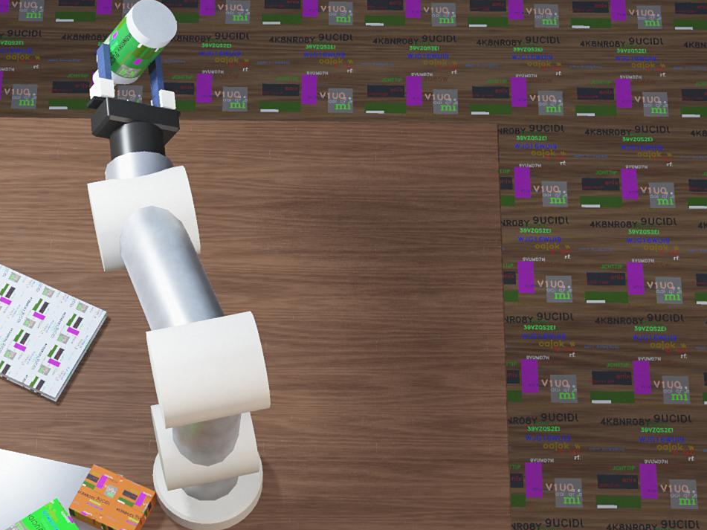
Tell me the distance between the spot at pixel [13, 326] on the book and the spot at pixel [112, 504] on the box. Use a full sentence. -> A string stretched from the spot at pixel [13, 326] on the book to the spot at pixel [112, 504] on the box would measure 0.3 meters.
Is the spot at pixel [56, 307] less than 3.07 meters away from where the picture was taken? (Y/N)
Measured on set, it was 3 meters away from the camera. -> Y
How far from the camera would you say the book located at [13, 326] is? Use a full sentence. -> The range from the camera to the book located at [13, 326] is 2.99 meters.
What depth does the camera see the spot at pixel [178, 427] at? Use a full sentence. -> In camera coordinates, the spot at pixel [178, 427] has a depth of 2.61 meters.
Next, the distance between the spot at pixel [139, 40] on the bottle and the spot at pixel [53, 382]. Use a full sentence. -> Between the spot at pixel [139, 40] on the bottle and the spot at pixel [53, 382], the distance is 0.49 meters.
